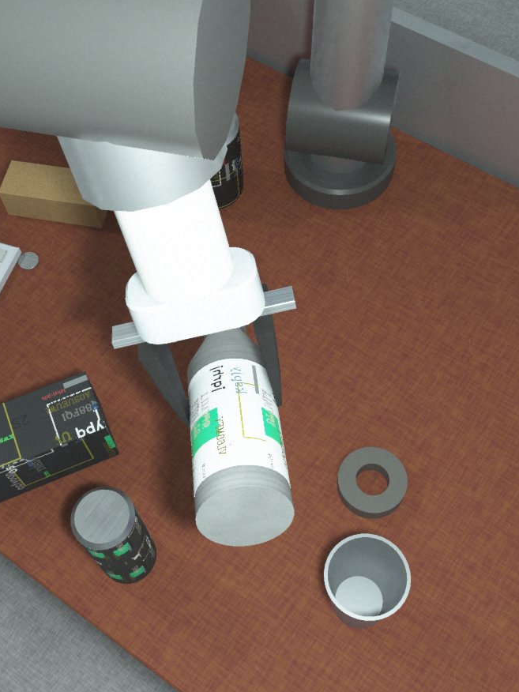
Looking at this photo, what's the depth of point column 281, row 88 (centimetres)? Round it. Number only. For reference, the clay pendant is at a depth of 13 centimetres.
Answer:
108
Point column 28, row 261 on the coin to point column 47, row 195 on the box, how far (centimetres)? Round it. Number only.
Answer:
8
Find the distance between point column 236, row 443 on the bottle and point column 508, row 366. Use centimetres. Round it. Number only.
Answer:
49
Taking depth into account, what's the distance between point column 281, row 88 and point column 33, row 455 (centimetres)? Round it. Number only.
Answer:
57
